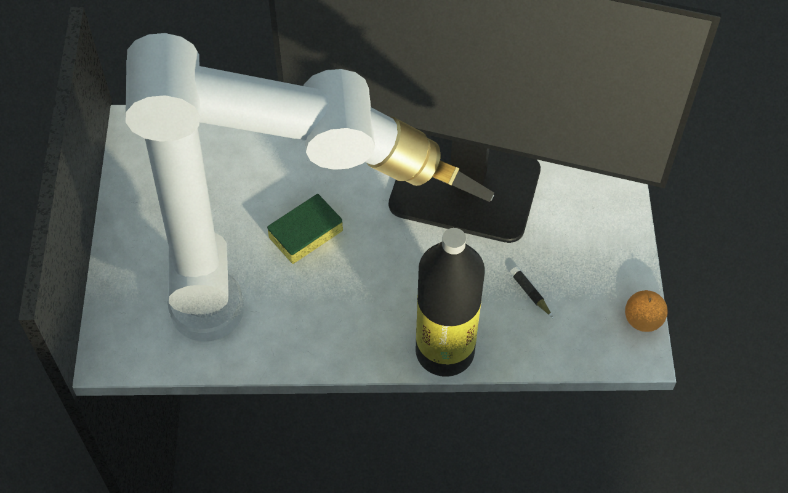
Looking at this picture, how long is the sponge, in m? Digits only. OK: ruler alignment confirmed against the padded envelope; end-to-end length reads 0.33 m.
0.11
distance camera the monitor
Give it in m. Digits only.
1.77
